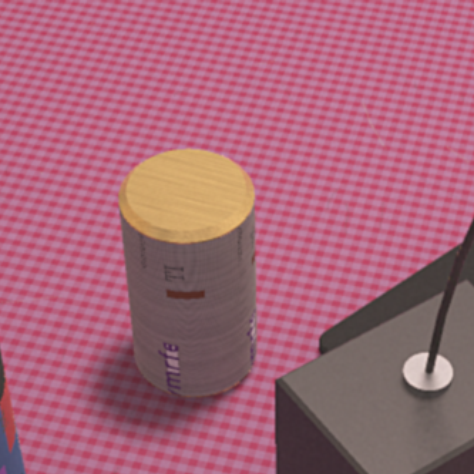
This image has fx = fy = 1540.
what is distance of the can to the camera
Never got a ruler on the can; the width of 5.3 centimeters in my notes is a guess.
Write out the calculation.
Physical span ≈ 6.4 cm
Edges: (128, 275), (256, 271)
Span in the image = √((256 - 128)² + (275 - 271)²) = 128 px
Depth = focal length × physical span / span in the image = 1540 × 6.4 / 128 = 77.0 cm
